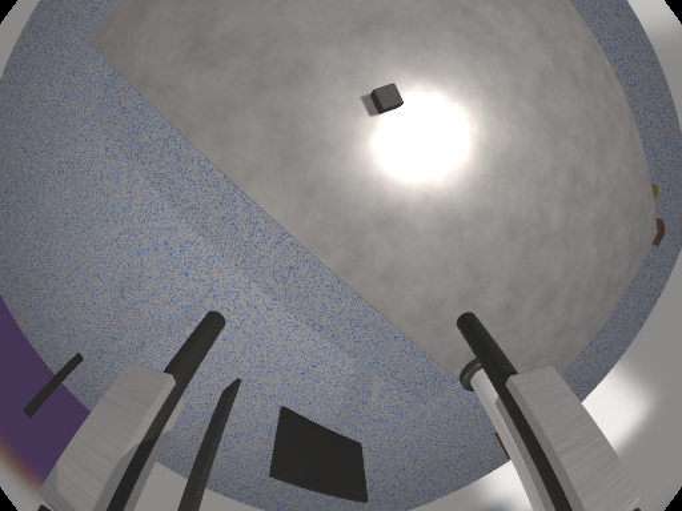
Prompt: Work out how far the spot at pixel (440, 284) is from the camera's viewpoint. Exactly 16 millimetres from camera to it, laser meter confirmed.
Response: 16 millimetres can't be right. It looks like about 380 millimetres.

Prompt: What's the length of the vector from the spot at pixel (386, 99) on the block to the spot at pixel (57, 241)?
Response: Approximately 2511 millimetres

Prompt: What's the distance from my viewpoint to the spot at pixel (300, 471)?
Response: Approximately 1209 millimetres

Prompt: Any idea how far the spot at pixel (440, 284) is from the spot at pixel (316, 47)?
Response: Approximately 395 millimetres

